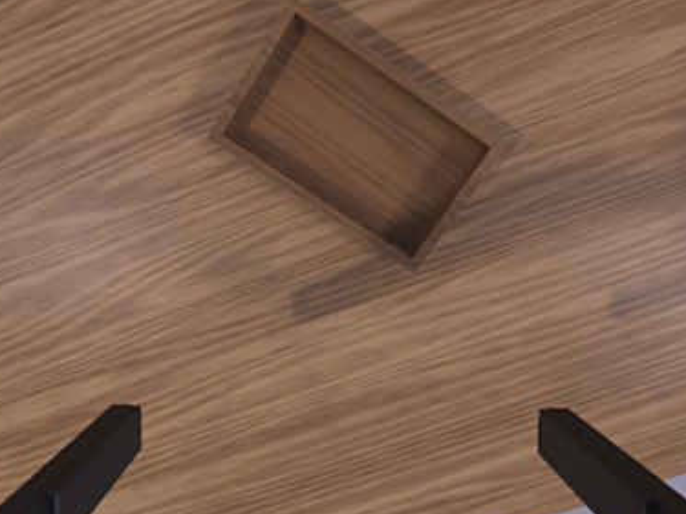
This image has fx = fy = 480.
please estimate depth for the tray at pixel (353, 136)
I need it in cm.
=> about 18.3 centimeters
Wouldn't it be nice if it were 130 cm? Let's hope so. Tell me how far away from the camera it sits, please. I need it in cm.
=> about 18.3 centimeters
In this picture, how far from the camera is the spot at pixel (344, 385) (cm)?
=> about 20.9 centimeters
